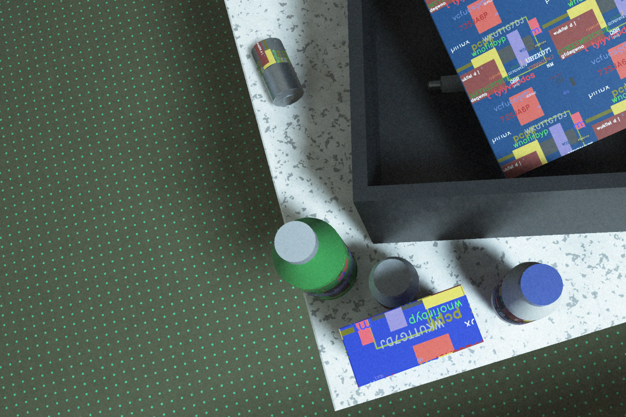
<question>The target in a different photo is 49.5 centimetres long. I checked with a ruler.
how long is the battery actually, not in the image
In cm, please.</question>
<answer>I make the battery about 6.8 centimetres.</answer>
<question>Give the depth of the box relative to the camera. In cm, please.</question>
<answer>Maybe 41.8 centimetres.</answer>
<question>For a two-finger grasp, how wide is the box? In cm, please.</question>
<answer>Around 4 centimetres, I'd say.</answer>
